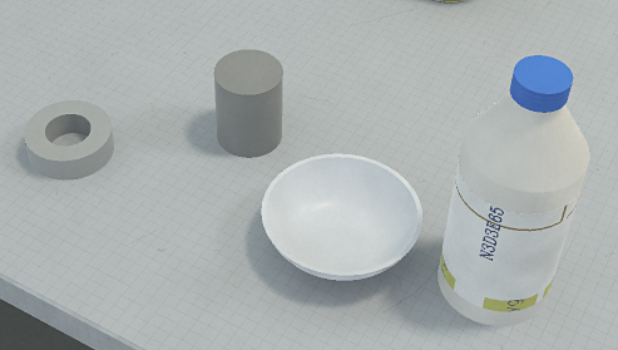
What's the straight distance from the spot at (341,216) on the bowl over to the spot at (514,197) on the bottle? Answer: 16 cm
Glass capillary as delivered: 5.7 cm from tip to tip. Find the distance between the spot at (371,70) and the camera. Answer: 80.7 cm
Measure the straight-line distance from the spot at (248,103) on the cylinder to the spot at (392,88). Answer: 13.9 cm
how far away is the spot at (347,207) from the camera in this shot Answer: 70.6 cm
